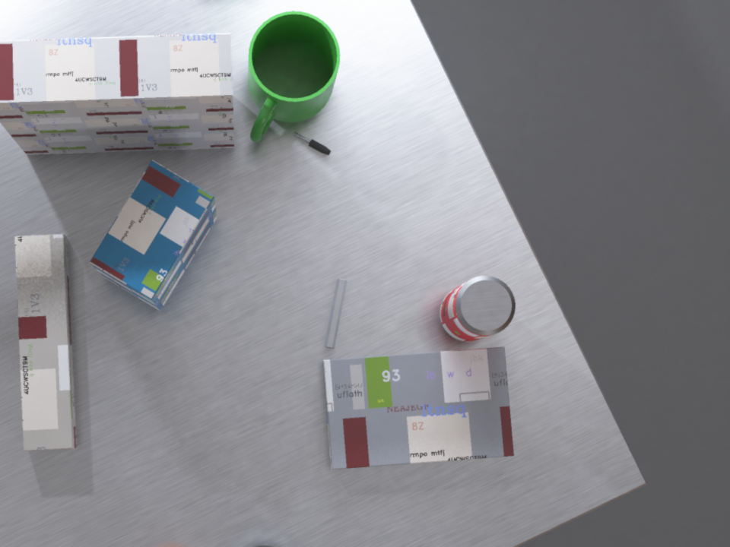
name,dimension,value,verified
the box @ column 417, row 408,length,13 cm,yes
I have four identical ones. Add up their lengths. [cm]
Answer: 52
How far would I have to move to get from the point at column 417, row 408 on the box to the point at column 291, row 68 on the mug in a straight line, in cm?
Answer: 26
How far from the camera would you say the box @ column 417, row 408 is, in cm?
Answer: 128
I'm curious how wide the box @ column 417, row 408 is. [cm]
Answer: 8
